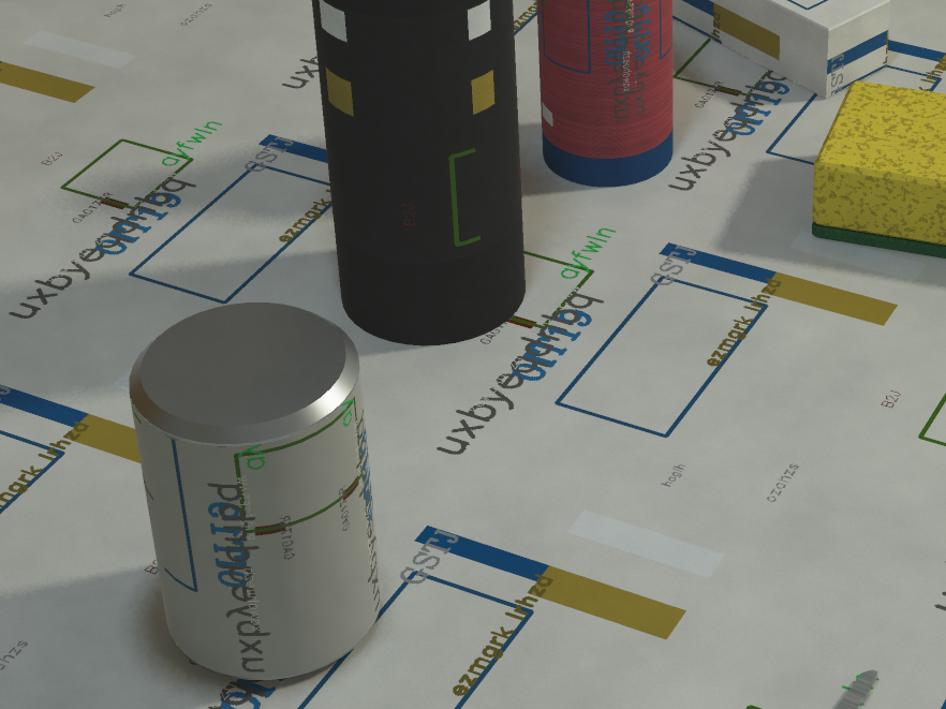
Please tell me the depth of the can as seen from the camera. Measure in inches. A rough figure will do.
I'd say 31 inches.

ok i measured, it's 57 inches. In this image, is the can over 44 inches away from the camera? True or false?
true

